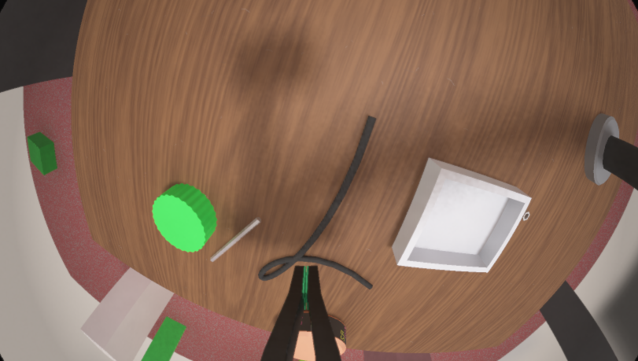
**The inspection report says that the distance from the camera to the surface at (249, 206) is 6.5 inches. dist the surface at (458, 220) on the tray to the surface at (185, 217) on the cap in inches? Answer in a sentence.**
As the crow flies, the surface at (458, 220) on the tray to the surface at (185, 217) on the cap is 8.4 inches.

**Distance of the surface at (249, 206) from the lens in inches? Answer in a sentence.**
The distance from the camera to the surface at (249, 206) is 6.5 inches.

